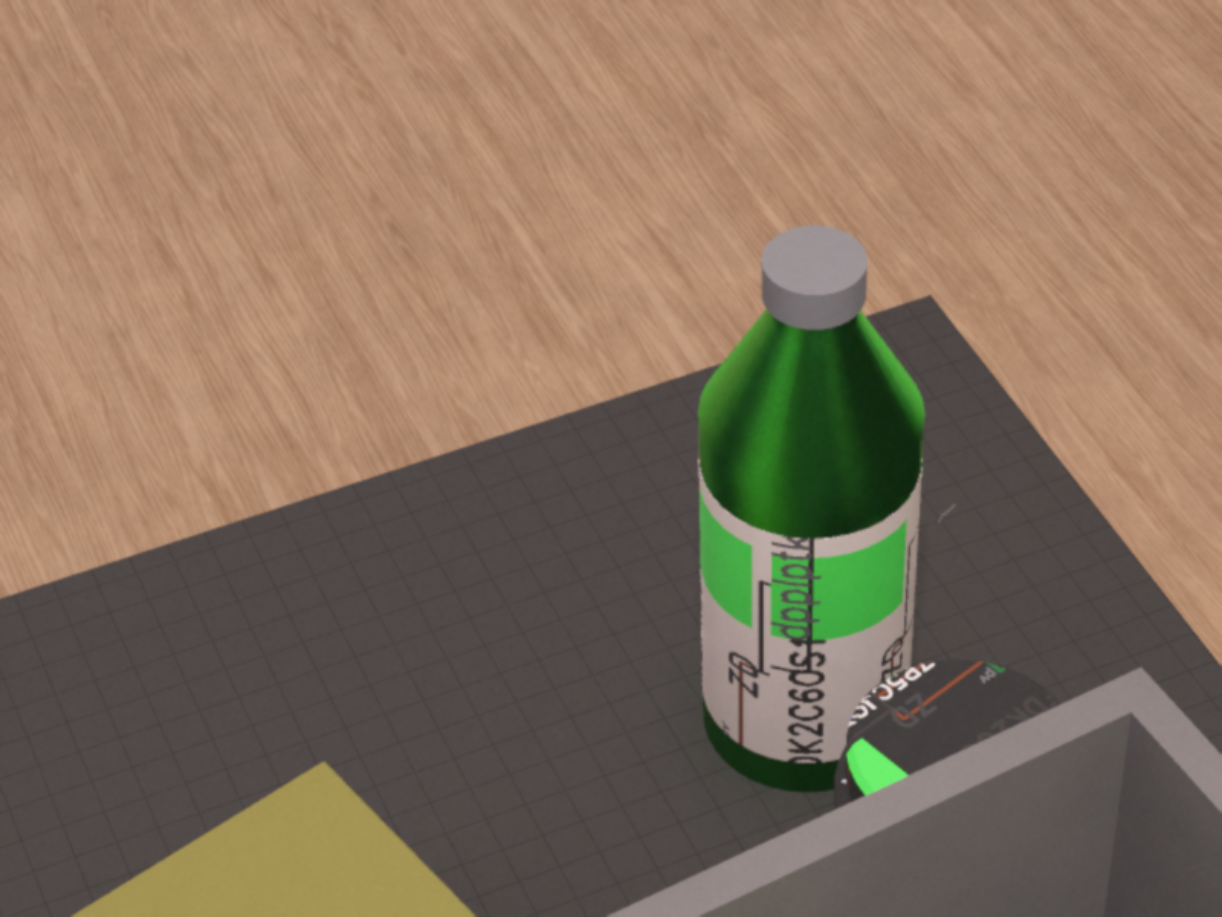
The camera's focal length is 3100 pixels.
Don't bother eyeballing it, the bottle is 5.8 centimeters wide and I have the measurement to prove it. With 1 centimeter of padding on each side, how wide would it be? That comes to 7.8 centimeters.
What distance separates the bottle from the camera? The depth of the bottle is 80.2 centimeters.
